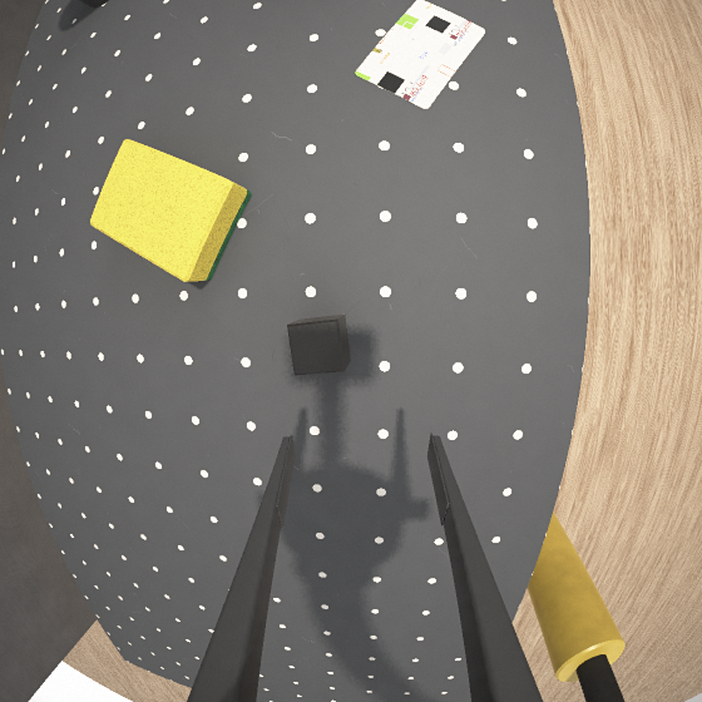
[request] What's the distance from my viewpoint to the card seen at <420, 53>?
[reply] Close to 18cm.
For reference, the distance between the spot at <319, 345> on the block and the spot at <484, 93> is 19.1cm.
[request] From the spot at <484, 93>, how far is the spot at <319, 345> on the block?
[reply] Straight line: 19.1cm.
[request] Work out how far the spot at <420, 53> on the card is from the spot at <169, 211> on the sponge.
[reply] 18.9cm
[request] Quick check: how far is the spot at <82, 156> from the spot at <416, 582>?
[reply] I get 45.7cm.
